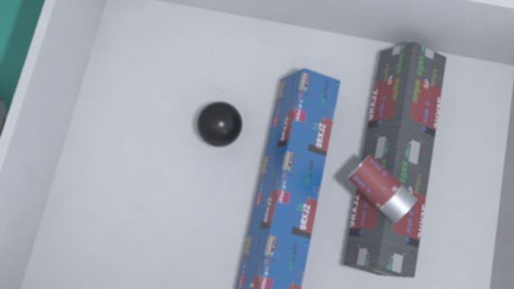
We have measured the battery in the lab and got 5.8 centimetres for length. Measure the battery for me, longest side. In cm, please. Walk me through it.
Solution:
Physical span ≈ 5.8 cm (given)
No estimate is needed, so the answer is 5.8 cm.
